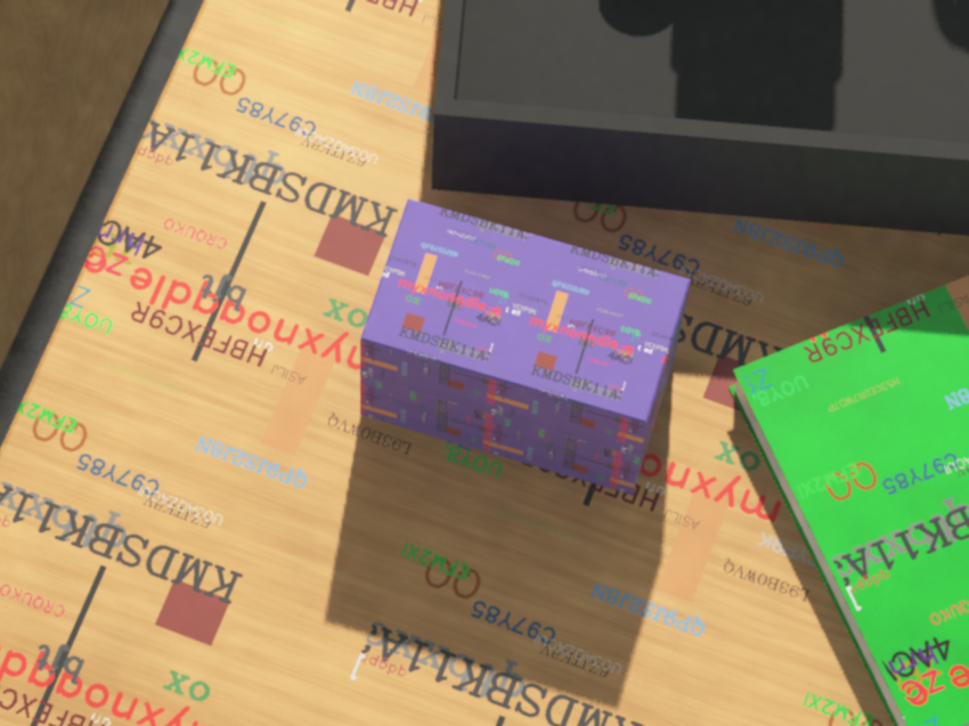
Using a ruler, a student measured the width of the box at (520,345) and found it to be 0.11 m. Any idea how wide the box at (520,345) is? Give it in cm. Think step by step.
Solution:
Actual size ≈ 11.0 cm (your figure)
Answer: 11.0 cm
